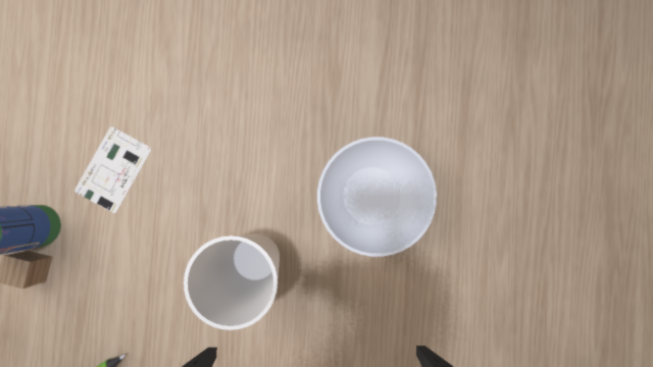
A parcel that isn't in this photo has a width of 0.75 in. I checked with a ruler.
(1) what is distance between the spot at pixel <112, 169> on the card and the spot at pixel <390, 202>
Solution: about 12.6 in
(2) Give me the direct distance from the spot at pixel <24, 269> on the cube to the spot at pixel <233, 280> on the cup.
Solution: about 8.6 in
